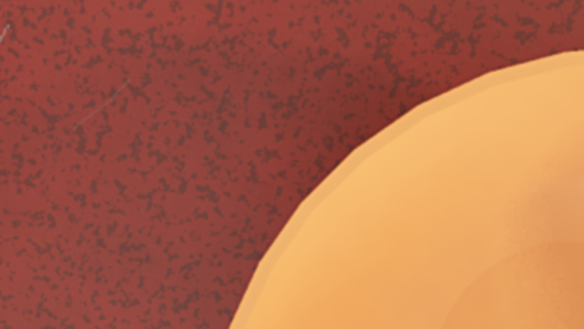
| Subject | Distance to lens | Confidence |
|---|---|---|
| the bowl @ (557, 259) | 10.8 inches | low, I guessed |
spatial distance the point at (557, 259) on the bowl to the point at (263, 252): 3.4 inches
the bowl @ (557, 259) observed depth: 9.7 inches
